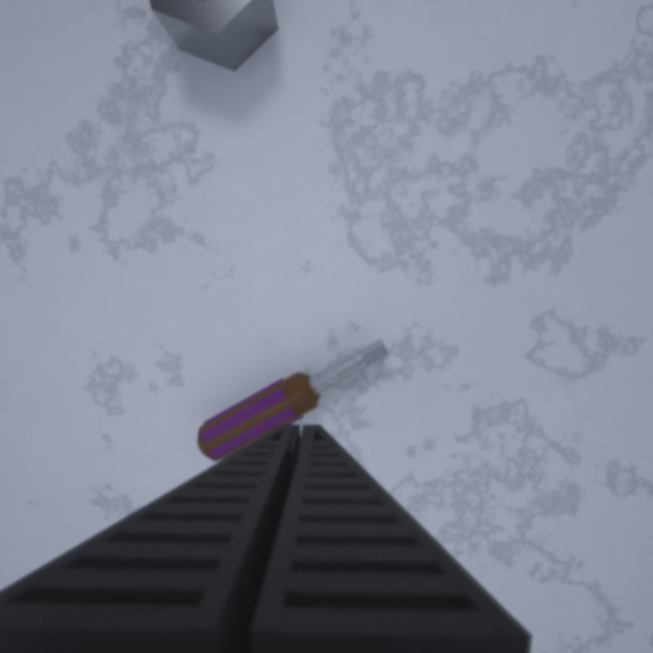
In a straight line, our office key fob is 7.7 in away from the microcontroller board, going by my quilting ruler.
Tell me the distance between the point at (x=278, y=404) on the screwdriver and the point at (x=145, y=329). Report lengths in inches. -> 2.7 in
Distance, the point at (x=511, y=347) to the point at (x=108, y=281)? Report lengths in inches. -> 6.8 in
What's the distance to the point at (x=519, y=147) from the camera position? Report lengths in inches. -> 5.3 in
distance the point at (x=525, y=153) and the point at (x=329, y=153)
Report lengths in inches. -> 3 in
